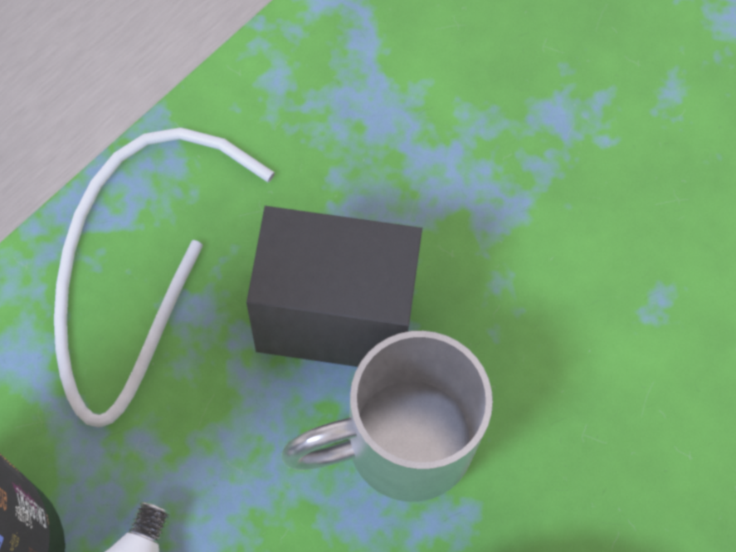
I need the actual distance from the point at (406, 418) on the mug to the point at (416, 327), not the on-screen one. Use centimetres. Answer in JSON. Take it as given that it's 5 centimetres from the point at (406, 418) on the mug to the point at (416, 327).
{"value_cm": 5}
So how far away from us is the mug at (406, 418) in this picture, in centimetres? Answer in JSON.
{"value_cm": 64.1}
